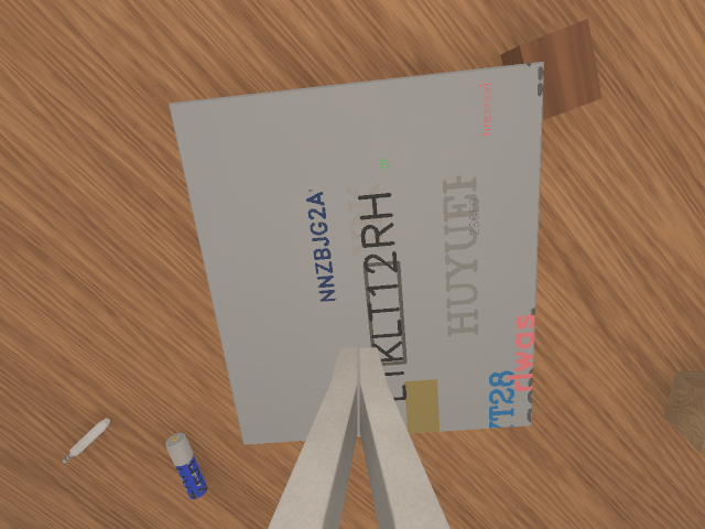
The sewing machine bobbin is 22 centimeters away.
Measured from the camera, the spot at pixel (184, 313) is 29.1 centimeters away.
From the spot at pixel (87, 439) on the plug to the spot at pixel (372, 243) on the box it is 27.2 centimeters.
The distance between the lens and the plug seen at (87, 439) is 31.8 centimeters.
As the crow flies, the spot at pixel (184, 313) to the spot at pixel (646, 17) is 32 centimeters.
